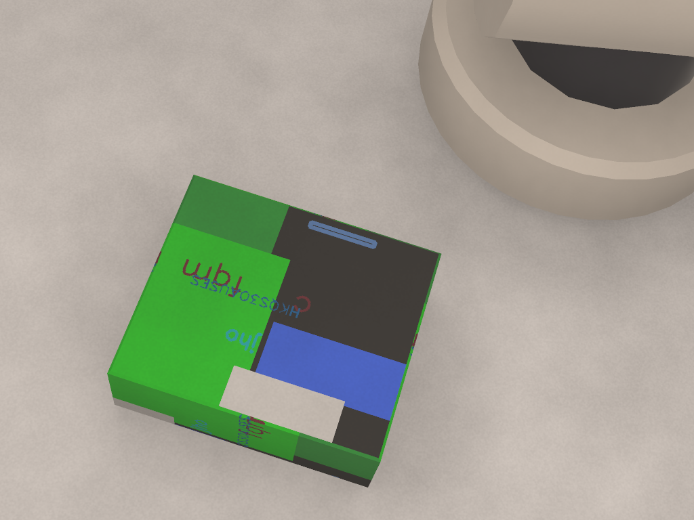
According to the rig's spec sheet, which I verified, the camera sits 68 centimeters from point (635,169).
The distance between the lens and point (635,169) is 68 centimeters.
